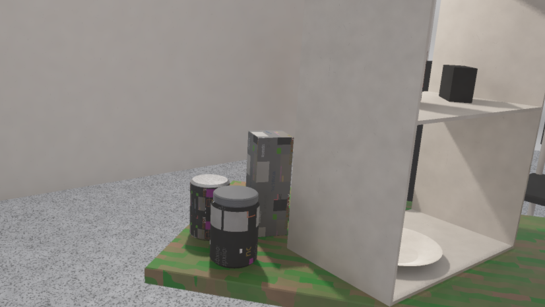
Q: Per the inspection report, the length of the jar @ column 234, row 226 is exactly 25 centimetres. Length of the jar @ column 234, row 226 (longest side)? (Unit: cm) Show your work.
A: Physical span ≈ 25.0 cm (your figure)
So the length is 25.0 cm.
